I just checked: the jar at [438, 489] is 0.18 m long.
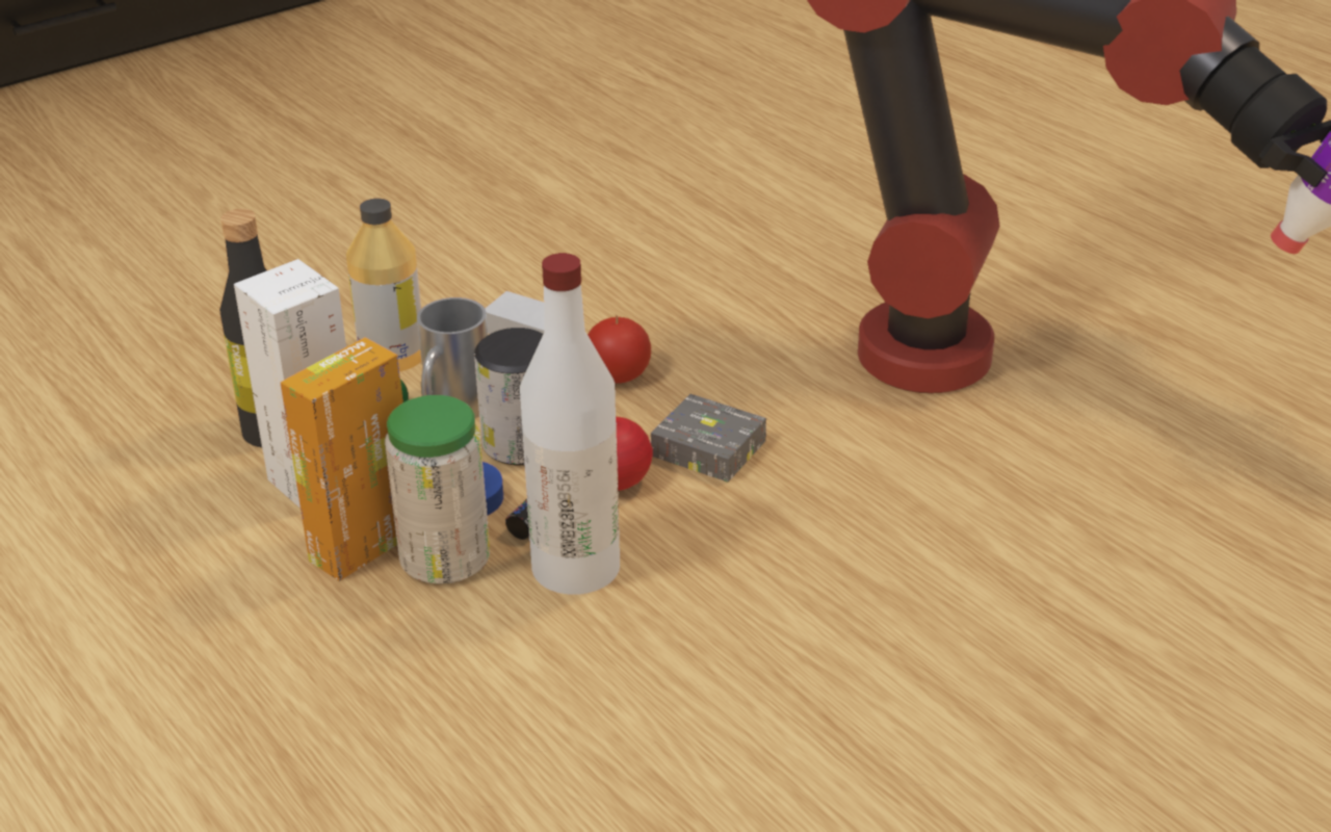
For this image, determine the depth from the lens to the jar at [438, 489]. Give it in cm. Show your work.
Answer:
Actual size ≈ 18.0 cm (from the question)
Opposite edges: (428, 395), (445, 582)
Size in pixels = √((445 - 428)² + (582 - 395)²) = 188 px
Focal length ≈ 1750 px
Distance from the camera = focal length × actual size / size in pixels = 1750 × 18.0 / 188 = 167.6 cm
